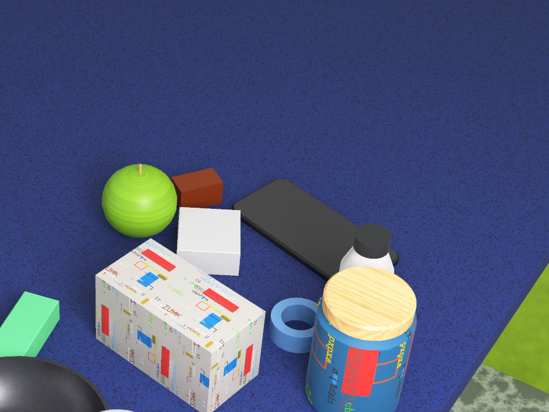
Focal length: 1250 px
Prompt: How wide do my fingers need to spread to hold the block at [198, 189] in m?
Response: 0.048

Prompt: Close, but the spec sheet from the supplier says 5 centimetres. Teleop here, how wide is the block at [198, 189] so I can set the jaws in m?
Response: 0.05

